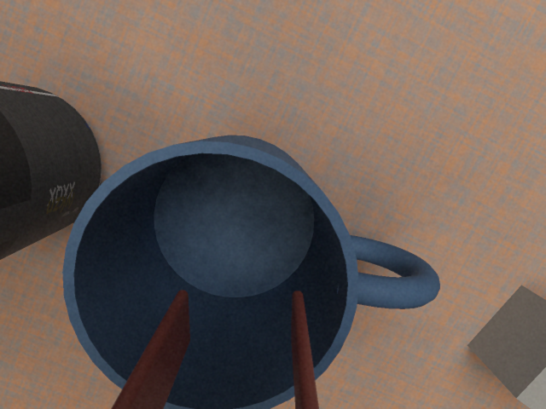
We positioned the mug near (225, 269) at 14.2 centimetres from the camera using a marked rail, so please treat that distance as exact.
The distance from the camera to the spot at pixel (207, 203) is 13.7 centimetres.
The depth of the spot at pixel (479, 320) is 15.1 centimetres.
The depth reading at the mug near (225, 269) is 14.2 centimetres.
